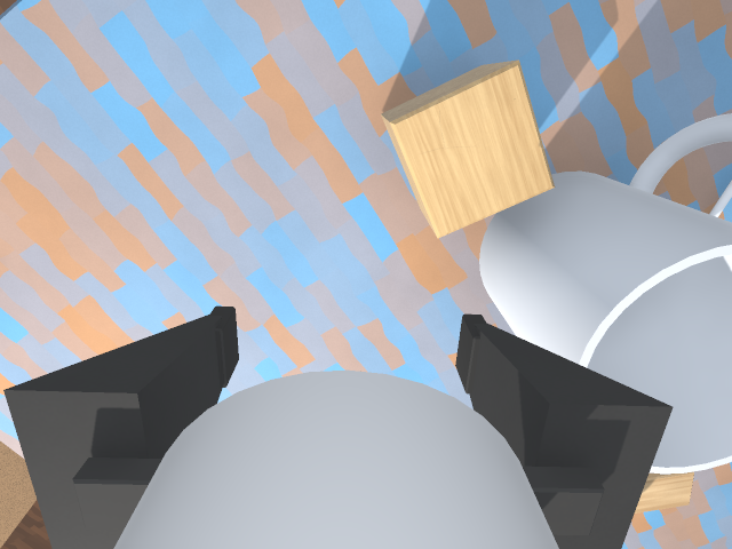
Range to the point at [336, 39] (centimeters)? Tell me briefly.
Depth: 18.8 cm.
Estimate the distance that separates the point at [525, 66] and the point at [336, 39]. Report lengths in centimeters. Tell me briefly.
I get 8.4 cm.
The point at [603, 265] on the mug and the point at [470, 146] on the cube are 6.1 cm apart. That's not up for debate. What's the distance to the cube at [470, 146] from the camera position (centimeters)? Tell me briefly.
16 cm.
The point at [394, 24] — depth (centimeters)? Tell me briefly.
It's 18.6 cm away.
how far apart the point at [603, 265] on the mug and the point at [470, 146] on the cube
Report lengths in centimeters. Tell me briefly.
Using the given value, 6.1 cm.
